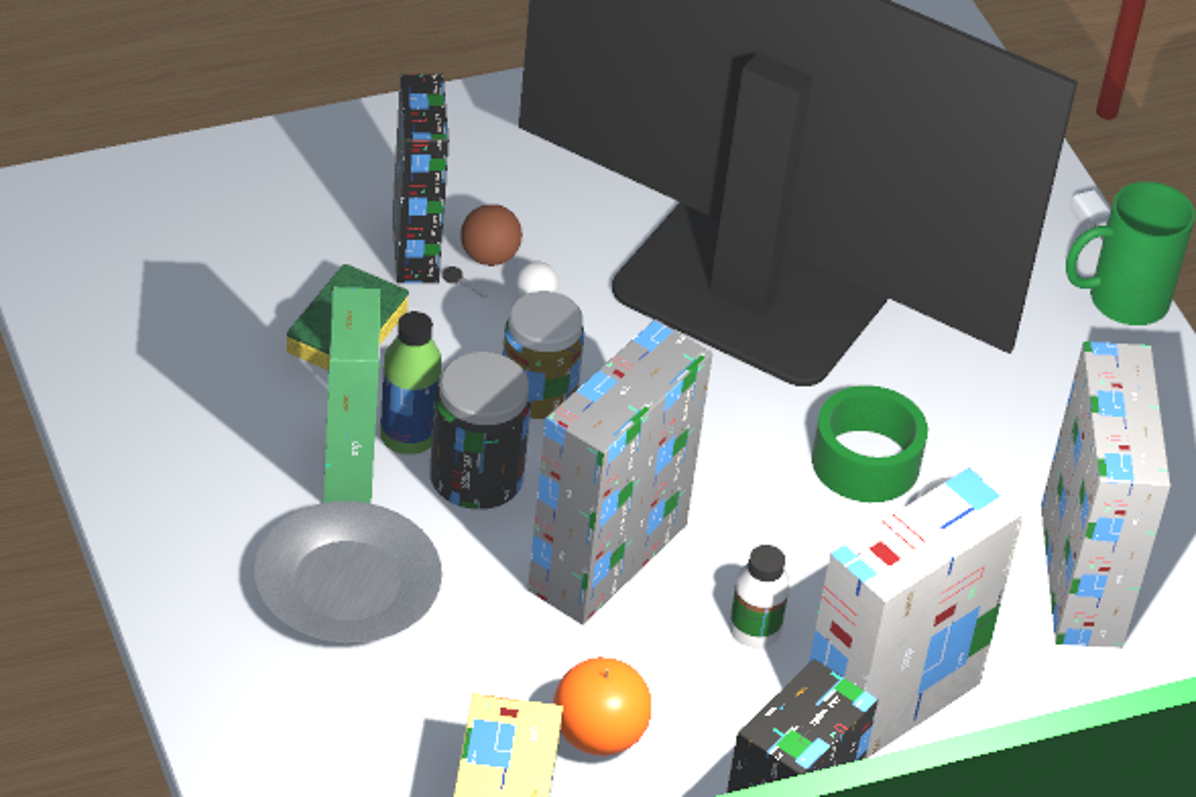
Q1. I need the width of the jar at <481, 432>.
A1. 8 centimetres

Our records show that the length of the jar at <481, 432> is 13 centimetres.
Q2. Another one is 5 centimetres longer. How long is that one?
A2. 18 centimetres

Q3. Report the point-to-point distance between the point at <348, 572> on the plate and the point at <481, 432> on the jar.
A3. 16 centimetres

